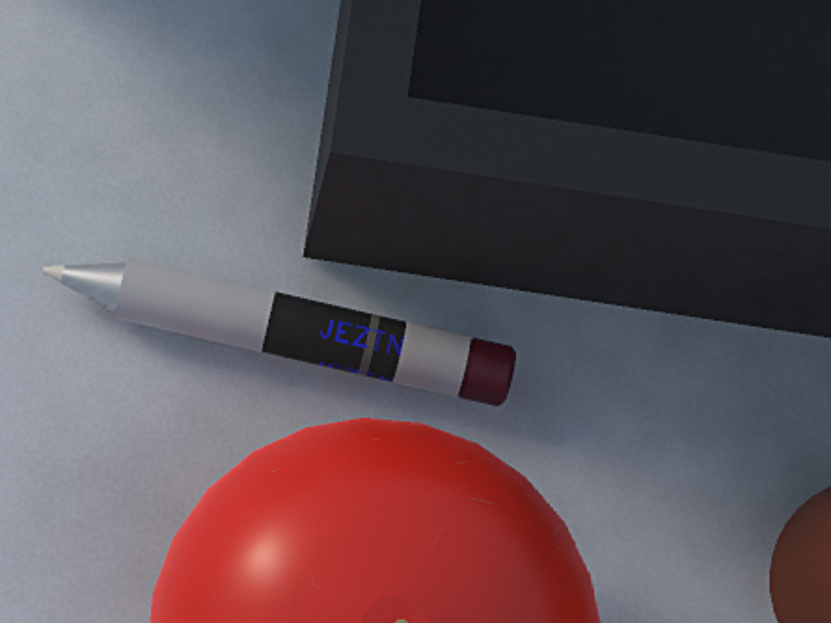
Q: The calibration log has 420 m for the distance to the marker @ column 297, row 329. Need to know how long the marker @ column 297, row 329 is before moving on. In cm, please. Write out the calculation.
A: 420 m can't be right, so I'll go by the picture.
Distance from the camera: about 42.3 cm
Edge pixels: (43, 269), (511, 377)
Span in pixels = sqrt((511 - 43)^2 + (377 - 269)^2) = 480 px
Focal length: about 2120 px
Physical span = distance from the camera * span in pixels / focal length = 42.3 * 480 / 2120 = 9.6 cm
